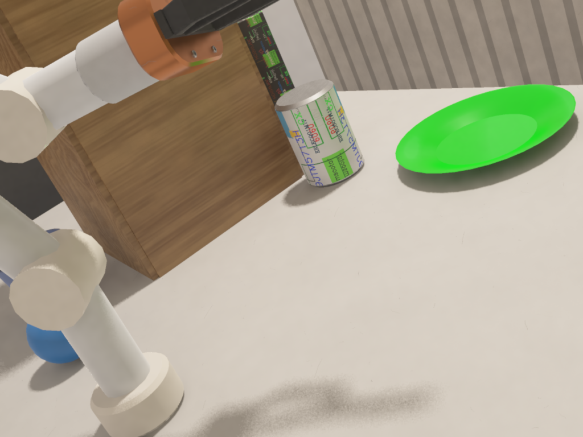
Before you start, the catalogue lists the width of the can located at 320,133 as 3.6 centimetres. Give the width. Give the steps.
True size ≈ 3.6 cm, as given
So the width is 3.6 cm.
